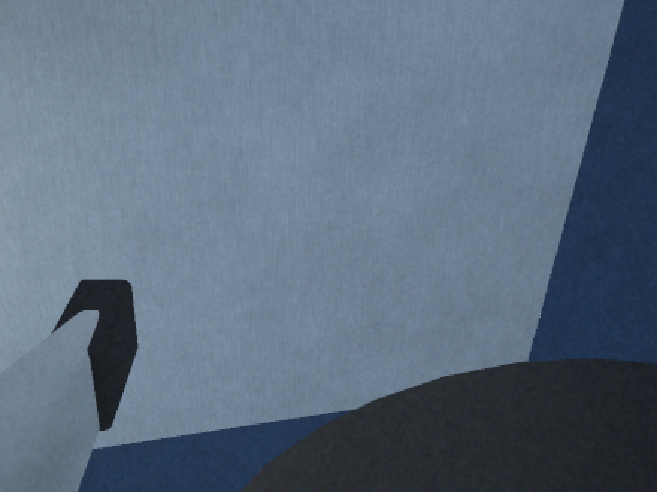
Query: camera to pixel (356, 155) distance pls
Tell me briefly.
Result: Close to 460 millimeters.
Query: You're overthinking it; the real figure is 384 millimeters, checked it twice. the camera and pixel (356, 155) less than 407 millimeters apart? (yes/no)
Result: Yes
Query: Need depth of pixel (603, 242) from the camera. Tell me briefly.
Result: That's 1395 millimeters.
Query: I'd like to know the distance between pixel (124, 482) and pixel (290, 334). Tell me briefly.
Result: It comes to 1174 millimeters.
